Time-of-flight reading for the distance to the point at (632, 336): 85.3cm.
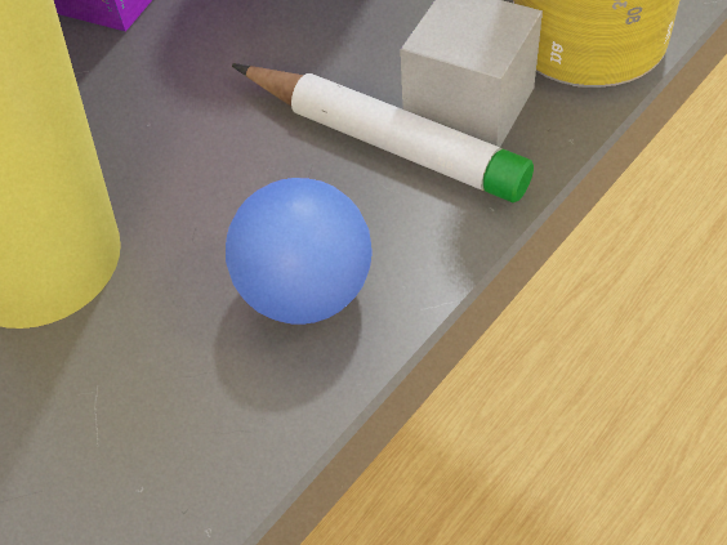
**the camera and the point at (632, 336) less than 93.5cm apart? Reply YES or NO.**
YES

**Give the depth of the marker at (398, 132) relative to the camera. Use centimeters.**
24.6

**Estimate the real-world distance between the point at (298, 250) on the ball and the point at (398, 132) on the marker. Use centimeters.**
6.1

